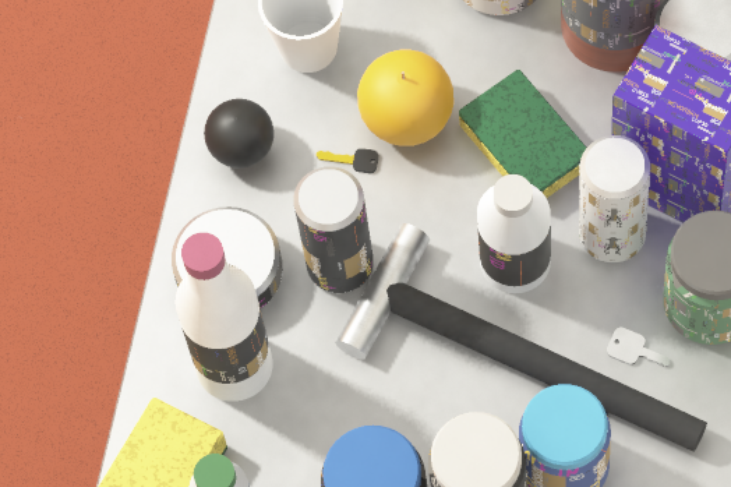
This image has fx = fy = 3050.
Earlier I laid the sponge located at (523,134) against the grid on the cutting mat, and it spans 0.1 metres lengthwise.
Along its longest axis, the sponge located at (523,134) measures 0.1 metres.
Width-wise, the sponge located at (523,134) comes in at 0.06 metres.
